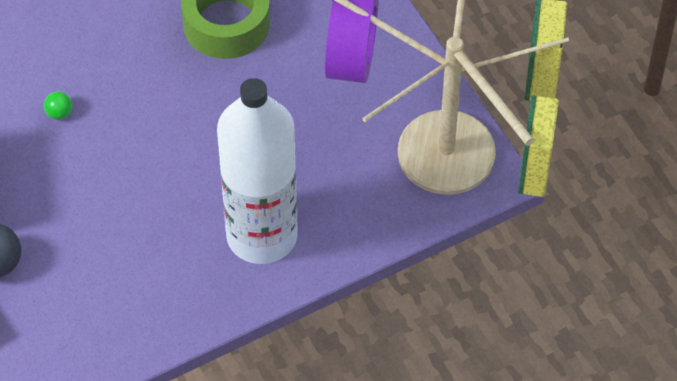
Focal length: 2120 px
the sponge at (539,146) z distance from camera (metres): 2.4
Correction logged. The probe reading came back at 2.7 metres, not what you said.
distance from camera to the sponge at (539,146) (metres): 2.7
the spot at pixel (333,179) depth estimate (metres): 3
